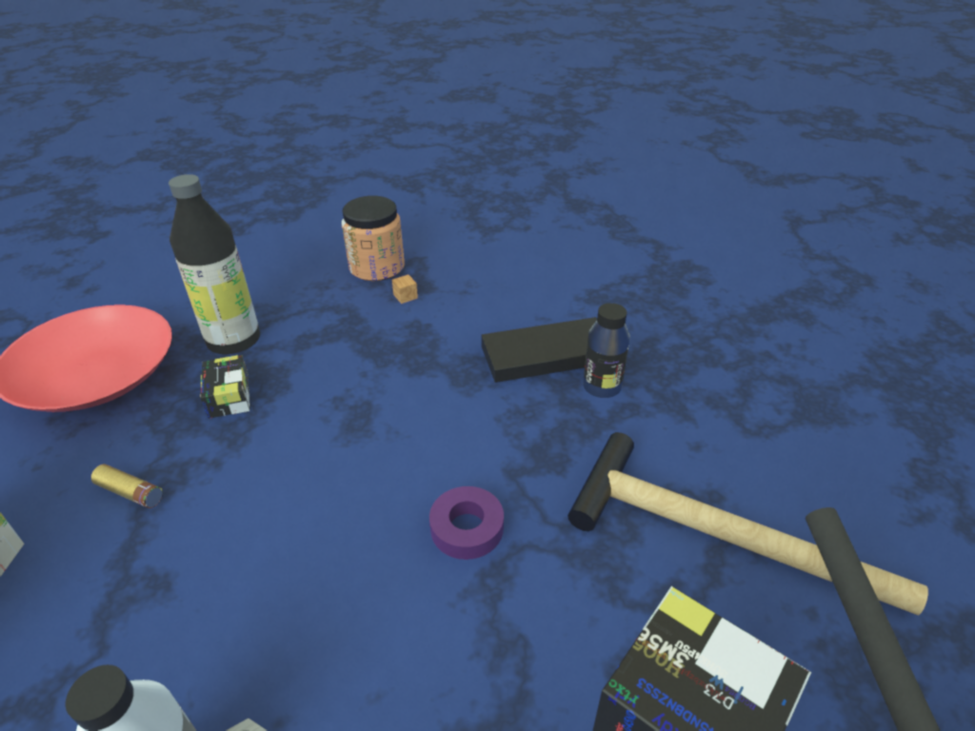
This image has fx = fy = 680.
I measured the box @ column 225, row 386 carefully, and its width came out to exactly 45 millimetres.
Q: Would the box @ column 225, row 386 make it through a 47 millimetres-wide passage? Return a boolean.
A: True
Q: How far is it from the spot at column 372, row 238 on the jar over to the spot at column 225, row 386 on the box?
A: About 262 millimetres.
